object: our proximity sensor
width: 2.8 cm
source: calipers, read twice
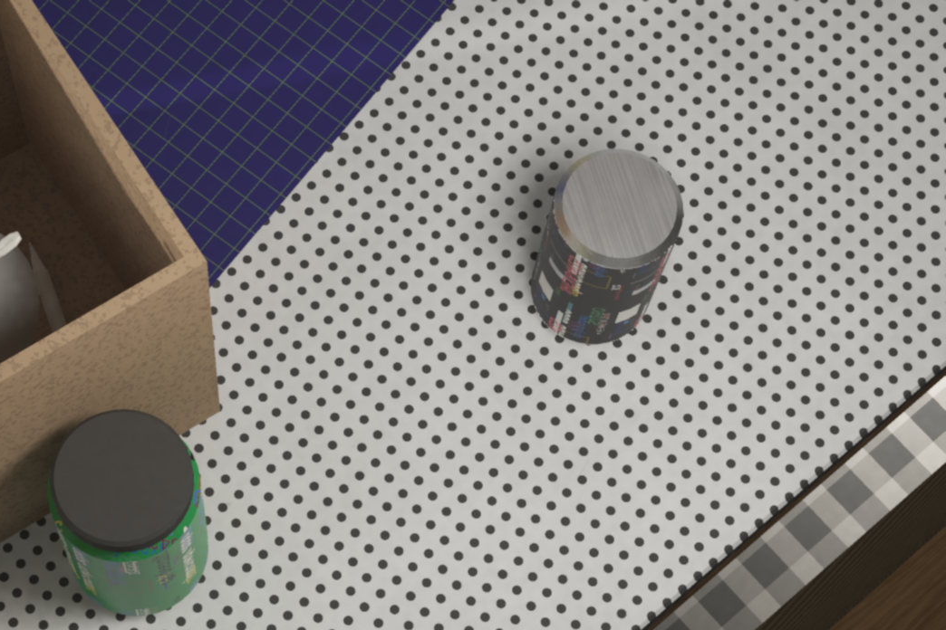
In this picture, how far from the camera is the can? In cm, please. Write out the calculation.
Actual size ≈ 6.3 cm
Endpoints: (545, 227), (664, 266)
Apparent size = √((664 − 545)² + (266 − 227)²) = 125 px
Focal length ≈ 2270 px
Distance = focal length × actual size / apparent size = 2270 × 6.3 / 125 = 114.4 cm
